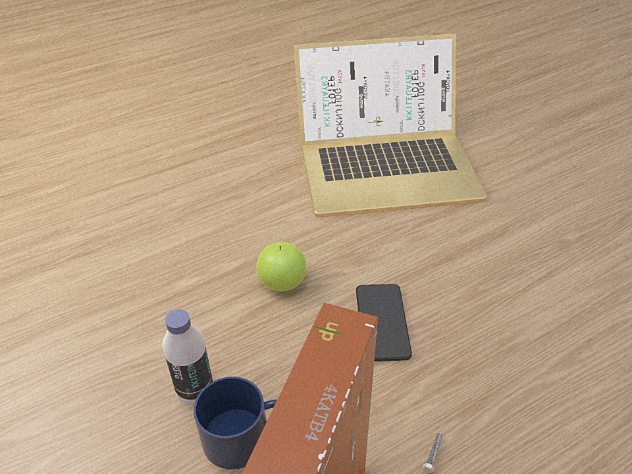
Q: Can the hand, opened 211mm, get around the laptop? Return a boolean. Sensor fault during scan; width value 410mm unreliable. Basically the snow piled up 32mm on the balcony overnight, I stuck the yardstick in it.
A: False
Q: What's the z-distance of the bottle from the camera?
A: Somewhere near 795mm.
